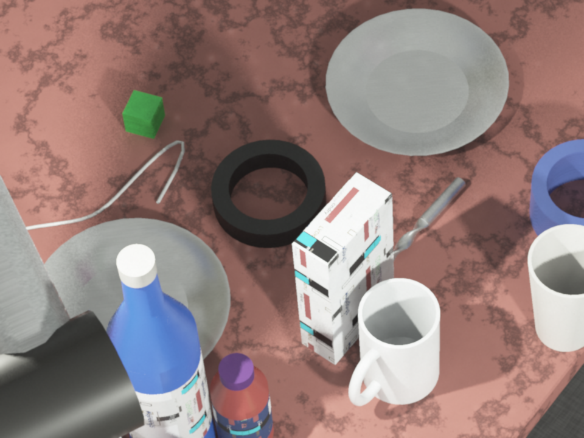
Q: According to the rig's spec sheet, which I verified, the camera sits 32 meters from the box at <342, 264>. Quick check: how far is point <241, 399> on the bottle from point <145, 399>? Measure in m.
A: 0.09 meters
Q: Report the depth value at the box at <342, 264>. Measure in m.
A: About 1.85 meters, going by the photo. Is 32 meters a typo?
